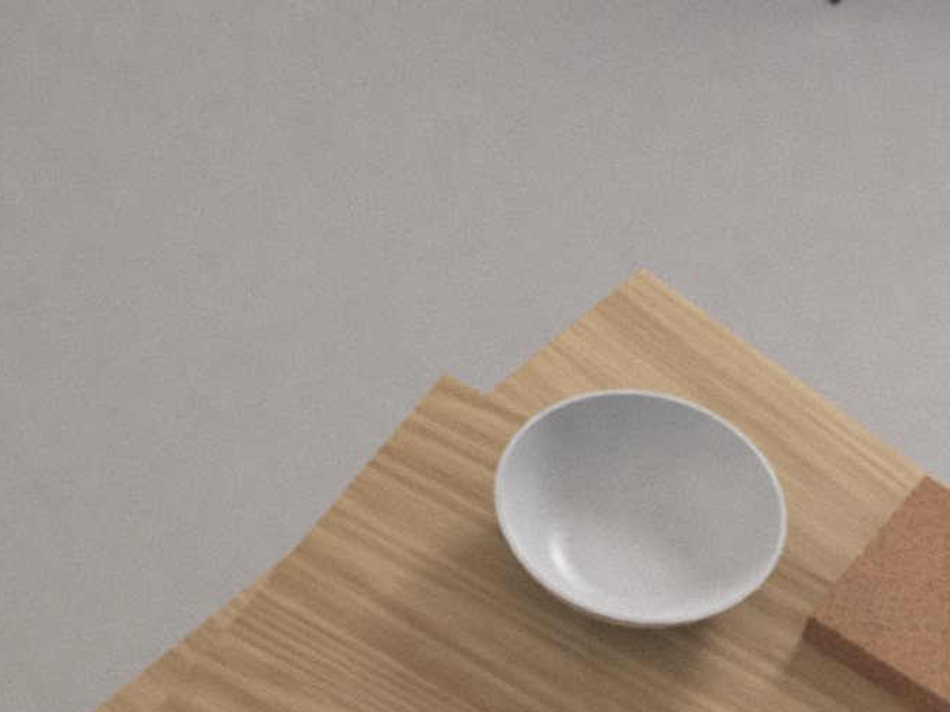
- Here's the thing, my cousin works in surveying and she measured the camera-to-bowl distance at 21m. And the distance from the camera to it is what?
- About 1.61m, going by the photo. Is 21m a typo?
